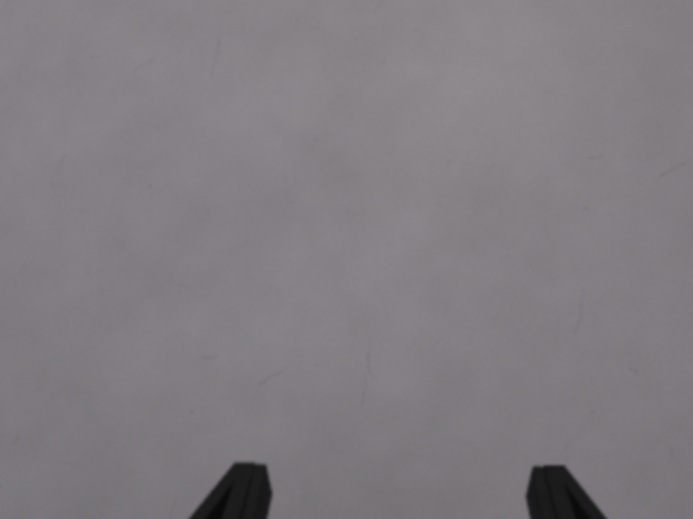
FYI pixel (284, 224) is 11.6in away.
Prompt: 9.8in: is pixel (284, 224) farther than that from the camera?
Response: Yes.

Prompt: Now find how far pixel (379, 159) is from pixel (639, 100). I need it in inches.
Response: 5.1in

